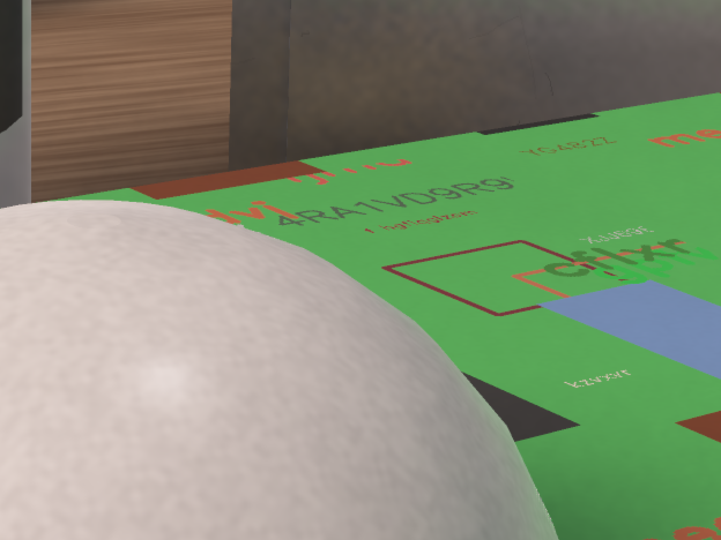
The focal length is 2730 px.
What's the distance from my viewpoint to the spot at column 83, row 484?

It's about 13.3 cm away.

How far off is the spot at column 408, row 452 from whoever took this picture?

14.1 cm or so.

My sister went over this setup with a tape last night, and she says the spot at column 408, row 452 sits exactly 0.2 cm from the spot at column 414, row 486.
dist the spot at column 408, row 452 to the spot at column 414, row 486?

That's given as 0.2 cm.

